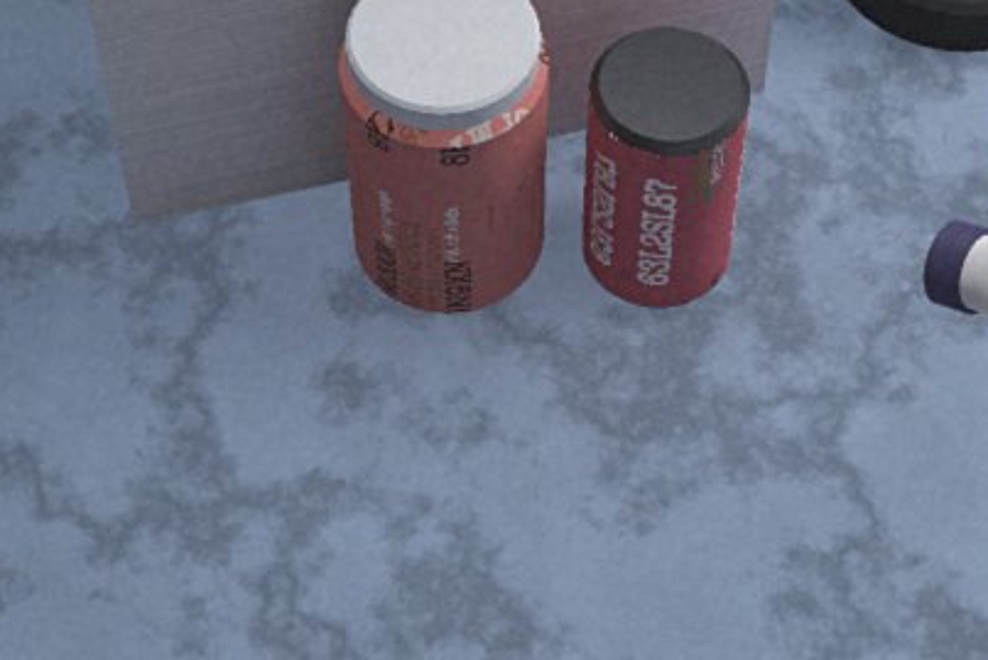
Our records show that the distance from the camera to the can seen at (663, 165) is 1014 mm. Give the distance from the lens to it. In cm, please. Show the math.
Depth ≈ 101.4 cm (from the question)
No estimate is needed, so the answer is 101.4 cm.
